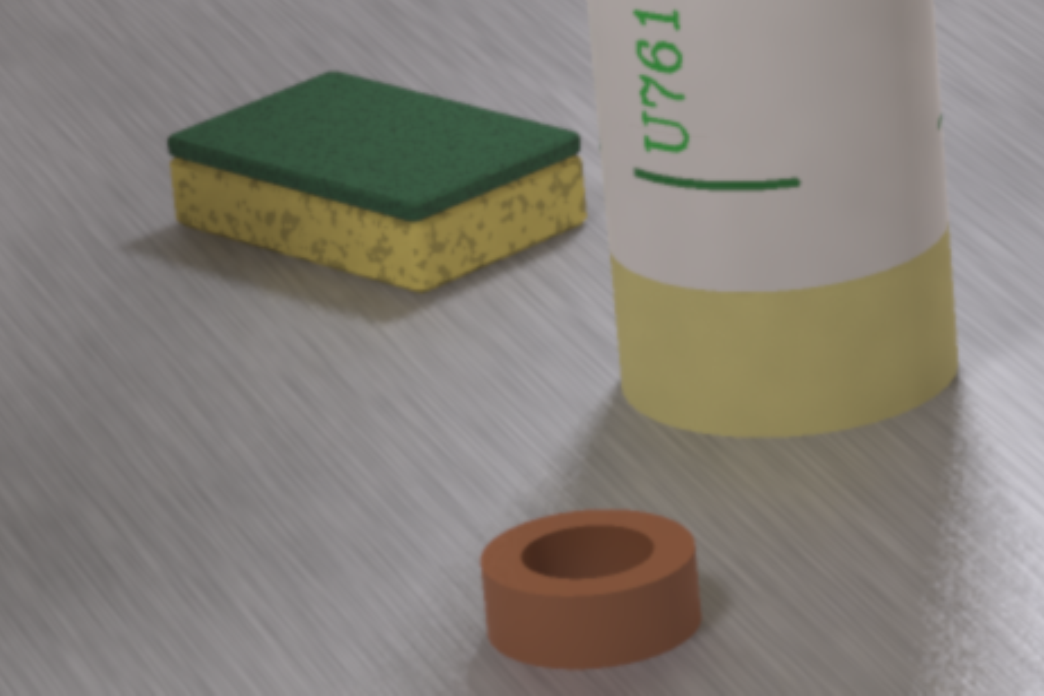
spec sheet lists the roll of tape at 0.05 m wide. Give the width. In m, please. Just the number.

0.05

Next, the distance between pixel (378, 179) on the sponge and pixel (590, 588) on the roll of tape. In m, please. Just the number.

0.27

